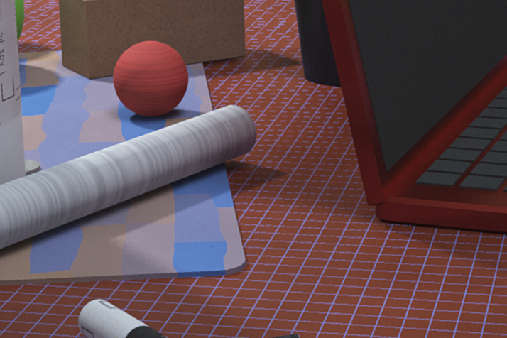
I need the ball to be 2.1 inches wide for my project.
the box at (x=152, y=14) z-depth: 37.9 inches
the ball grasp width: 1.5 inches
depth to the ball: 33.3 inches
